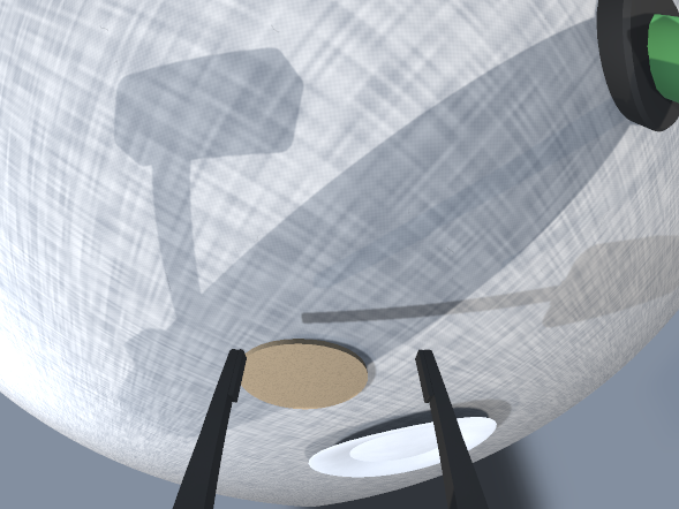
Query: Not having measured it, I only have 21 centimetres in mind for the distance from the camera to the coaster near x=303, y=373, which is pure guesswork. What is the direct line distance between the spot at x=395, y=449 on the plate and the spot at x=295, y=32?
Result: 40.7 centimetres
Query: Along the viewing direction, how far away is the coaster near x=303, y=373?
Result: 18.2 centimetres
